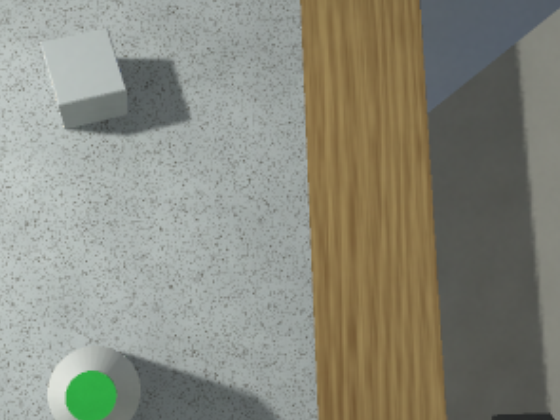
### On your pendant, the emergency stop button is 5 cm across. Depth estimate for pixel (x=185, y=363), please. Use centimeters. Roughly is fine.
52

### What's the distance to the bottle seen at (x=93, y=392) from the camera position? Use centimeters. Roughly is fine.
36

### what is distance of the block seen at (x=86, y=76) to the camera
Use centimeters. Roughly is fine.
50

